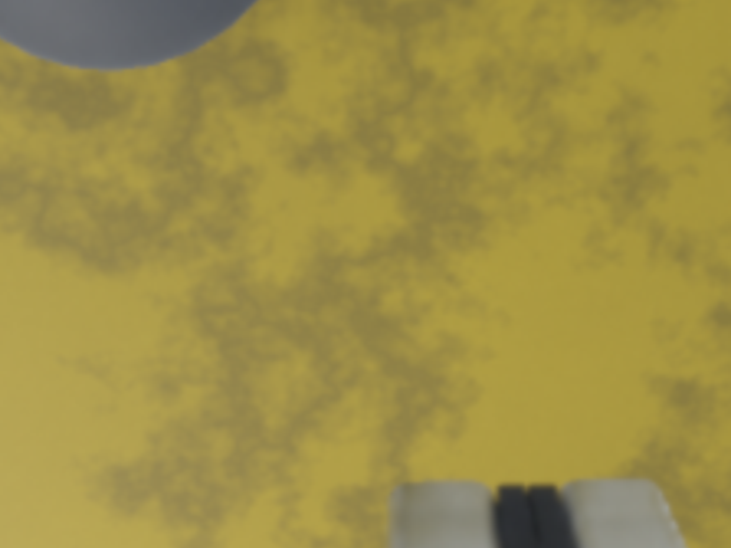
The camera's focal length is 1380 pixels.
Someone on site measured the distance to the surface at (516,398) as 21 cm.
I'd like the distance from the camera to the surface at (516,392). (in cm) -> 20.9 cm.
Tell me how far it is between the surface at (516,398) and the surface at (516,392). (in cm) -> 0.1 cm.
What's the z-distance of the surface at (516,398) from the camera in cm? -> 21 cm.
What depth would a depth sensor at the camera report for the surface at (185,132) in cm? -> 18.9 cm.
